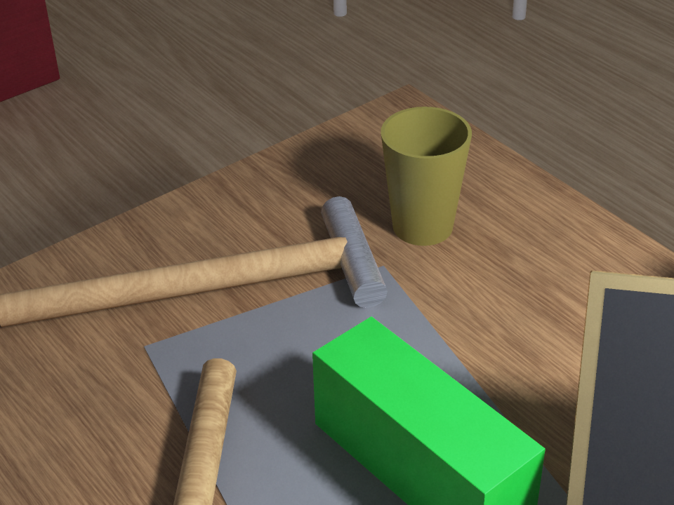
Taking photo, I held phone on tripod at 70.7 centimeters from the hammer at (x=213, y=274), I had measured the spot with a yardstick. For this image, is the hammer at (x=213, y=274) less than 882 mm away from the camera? yes
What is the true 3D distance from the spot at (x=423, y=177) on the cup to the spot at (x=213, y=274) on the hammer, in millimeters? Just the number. 134
